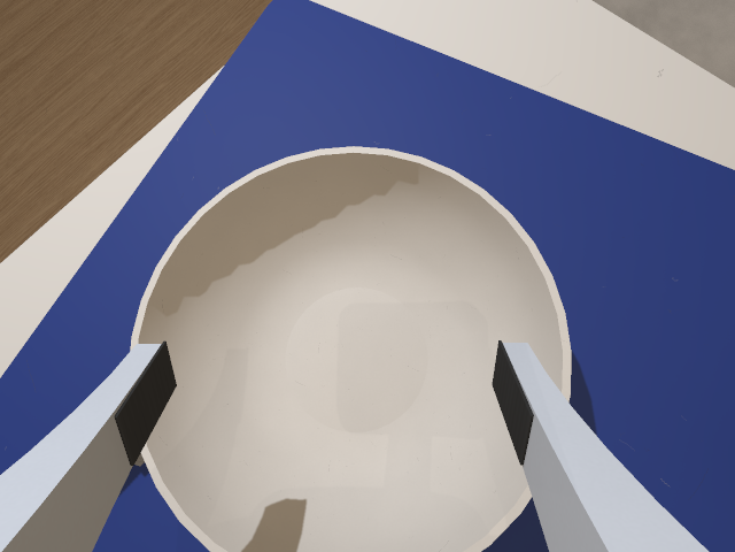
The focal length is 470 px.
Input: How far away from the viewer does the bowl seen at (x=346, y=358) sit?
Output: 22 cm.
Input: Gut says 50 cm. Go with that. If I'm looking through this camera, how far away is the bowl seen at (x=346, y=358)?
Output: It's about 22 cm away.
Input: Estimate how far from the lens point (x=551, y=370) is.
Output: That's 17 cm.
